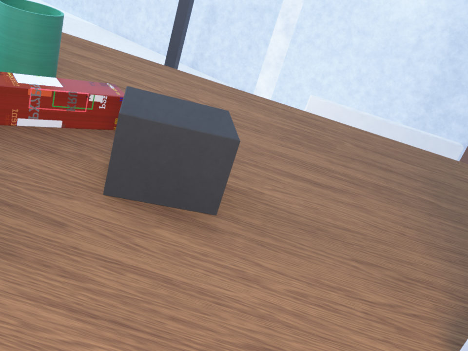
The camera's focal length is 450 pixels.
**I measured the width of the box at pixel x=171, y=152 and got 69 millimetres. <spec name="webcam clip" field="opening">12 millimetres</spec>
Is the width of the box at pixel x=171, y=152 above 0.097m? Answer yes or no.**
no

